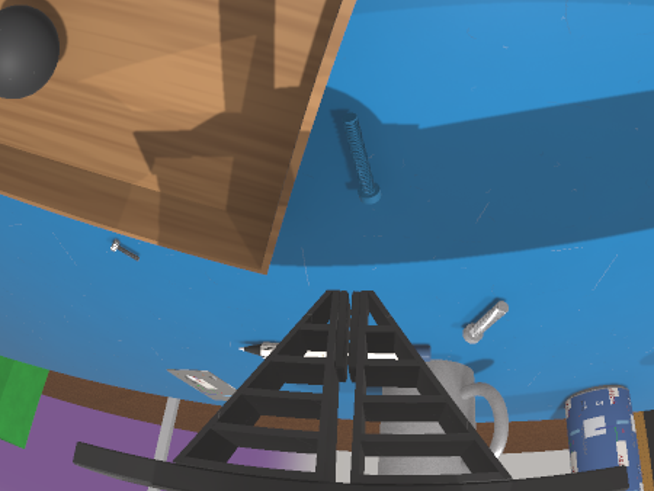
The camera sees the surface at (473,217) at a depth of 0.21 m.
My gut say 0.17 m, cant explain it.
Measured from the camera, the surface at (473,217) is 0.21 m away.
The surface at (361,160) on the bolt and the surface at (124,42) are 0.1 m apart.
